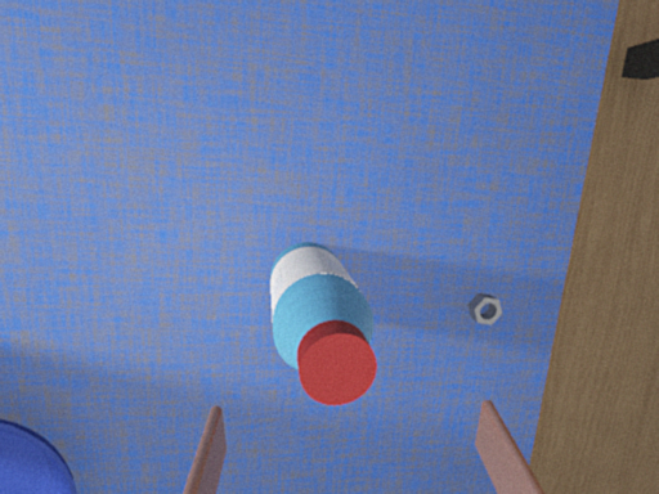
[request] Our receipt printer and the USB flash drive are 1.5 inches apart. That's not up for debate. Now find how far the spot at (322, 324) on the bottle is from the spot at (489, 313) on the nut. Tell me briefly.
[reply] My estimate is 7.1 inches.
